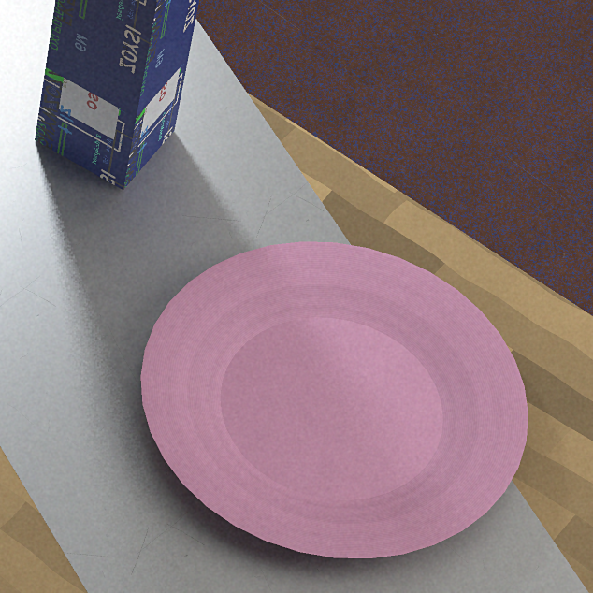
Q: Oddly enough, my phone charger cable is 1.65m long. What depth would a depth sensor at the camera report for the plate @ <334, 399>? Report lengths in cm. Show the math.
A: Physical size ≈ 26.5 cm
Edge pixels: (148, 342), (520, 457)
Size in the image = sqrt((520 - 148)^2 + (457 - 342)^2) = 389 px
Focal length ≈ 3960 px
Depth = focal length * physical size / size in the image = 3960 * 26.5 / 389 = 269.8 cm
